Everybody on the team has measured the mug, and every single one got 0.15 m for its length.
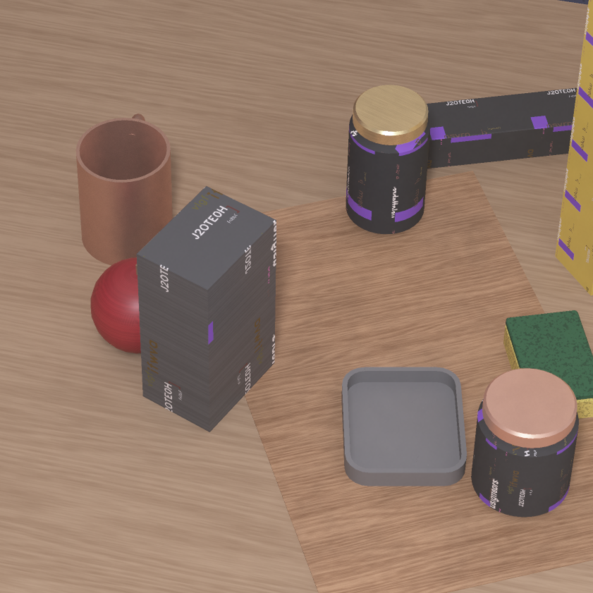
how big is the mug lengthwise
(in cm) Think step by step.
Actual size ≈ 15.0 cm (as stated)
There's nothing to calculate: the length is 15.0 cm.
